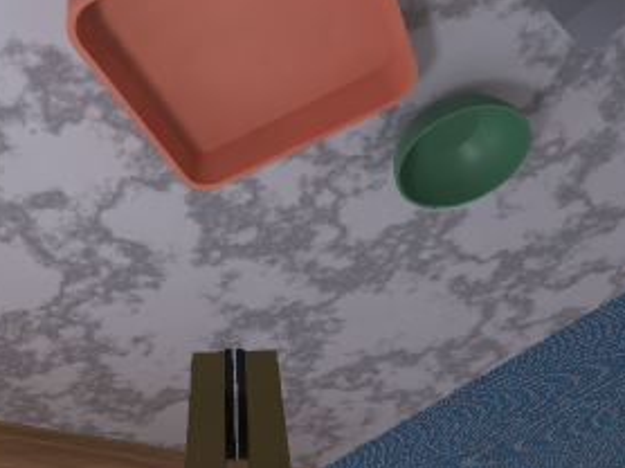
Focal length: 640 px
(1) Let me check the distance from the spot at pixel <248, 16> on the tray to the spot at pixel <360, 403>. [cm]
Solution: 63.7 cm.
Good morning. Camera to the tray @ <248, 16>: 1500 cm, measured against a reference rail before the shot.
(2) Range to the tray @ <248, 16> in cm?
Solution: 1500 cm can't be right. It looks like about 43.3 cm.
